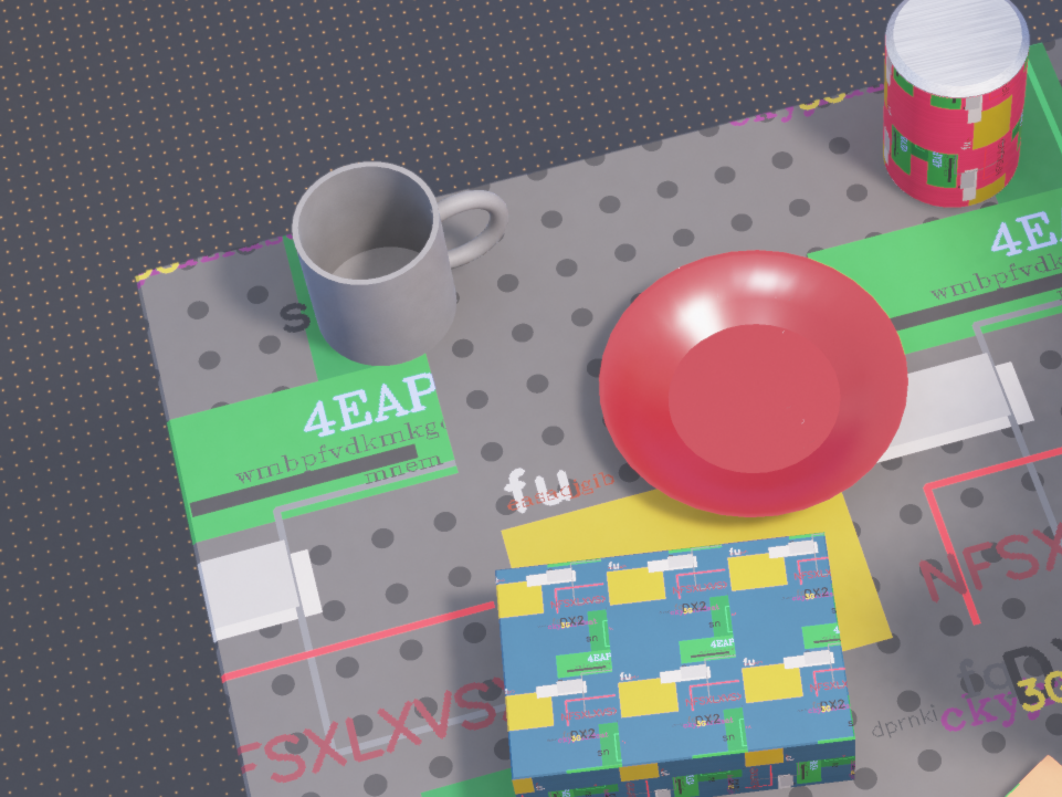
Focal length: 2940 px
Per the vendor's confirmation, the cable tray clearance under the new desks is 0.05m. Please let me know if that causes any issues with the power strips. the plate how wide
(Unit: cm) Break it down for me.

Distance ≈ 151.1 cm
Edges: (599, 383), (907, 383)
Size in the image = 907 - 599 = 308 px
Physical size = distance · size in the image / focal length = 151.1 · 308 / 2940 = 15.8 cm
